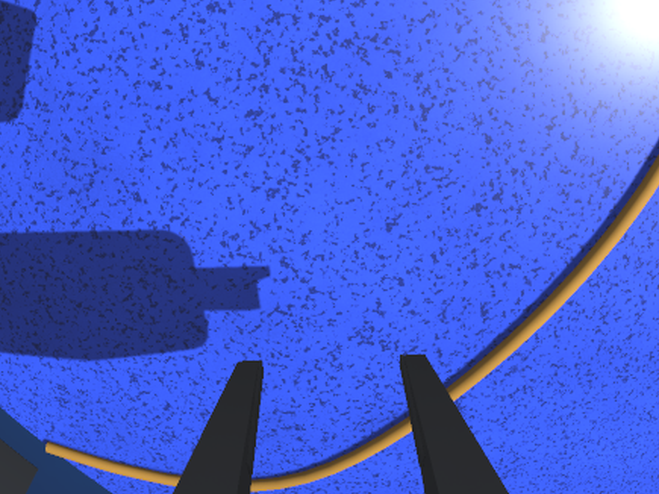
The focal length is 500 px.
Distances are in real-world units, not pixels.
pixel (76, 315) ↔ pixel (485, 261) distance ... 6.3 in
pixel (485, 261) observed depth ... 6.9 in
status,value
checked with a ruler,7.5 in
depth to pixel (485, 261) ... 7.5 in
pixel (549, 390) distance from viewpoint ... 8.8 in
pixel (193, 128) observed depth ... 6.6 in
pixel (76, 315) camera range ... 8 in
